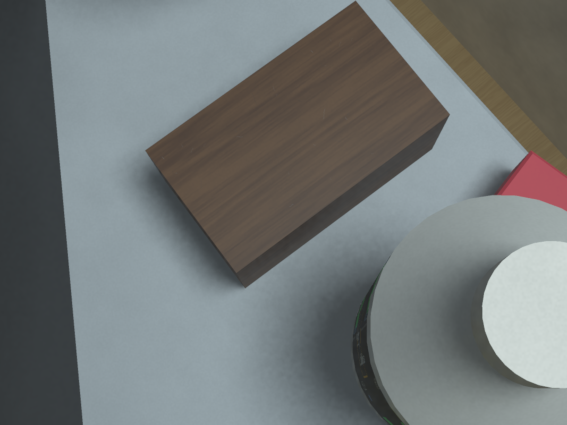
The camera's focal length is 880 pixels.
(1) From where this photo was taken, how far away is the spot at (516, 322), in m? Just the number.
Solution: 0.178
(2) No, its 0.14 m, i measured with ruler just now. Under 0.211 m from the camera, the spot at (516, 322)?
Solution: Yes
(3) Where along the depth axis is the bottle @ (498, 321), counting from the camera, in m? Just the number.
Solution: 0.14
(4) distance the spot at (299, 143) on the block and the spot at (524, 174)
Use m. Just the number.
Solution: 0.062
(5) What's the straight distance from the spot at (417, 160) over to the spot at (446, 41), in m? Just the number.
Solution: 0.697
